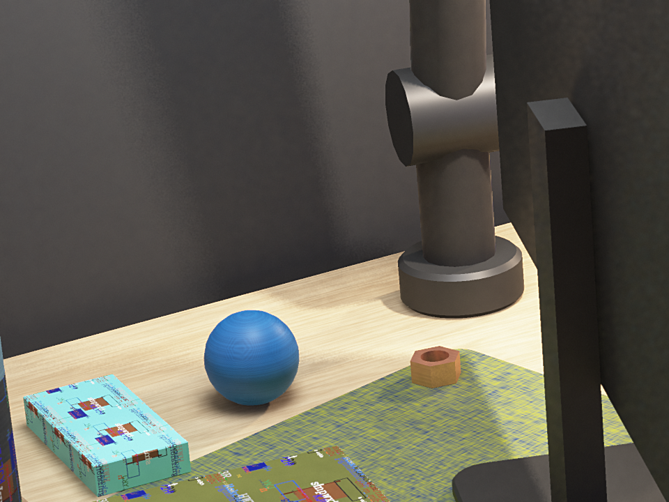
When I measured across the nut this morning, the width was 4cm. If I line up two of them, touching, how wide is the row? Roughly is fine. 8cm.
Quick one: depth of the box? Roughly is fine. 231cm.
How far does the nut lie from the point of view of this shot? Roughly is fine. 241cm.
